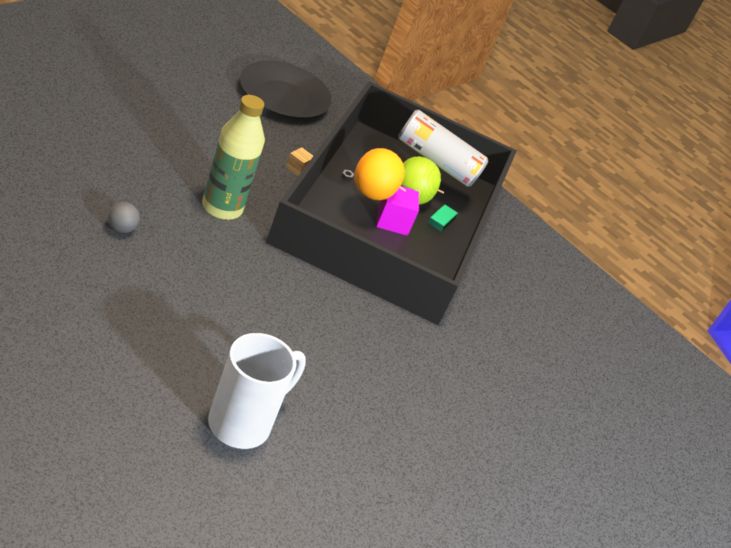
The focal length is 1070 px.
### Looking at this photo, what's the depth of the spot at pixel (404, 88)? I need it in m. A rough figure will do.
3.3m

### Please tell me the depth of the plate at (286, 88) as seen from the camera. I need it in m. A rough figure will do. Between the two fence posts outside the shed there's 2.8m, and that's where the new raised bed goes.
1.8m

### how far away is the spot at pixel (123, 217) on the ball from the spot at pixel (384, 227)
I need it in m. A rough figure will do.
0.4m

